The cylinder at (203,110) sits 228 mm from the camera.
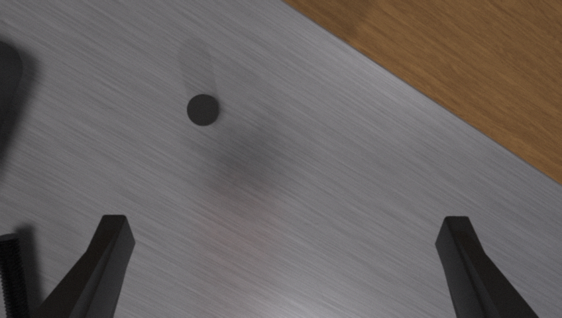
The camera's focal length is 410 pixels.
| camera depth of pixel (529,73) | 1013 mm. |
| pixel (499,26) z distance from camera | 990 mm. |
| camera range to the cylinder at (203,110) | 228 mm. |
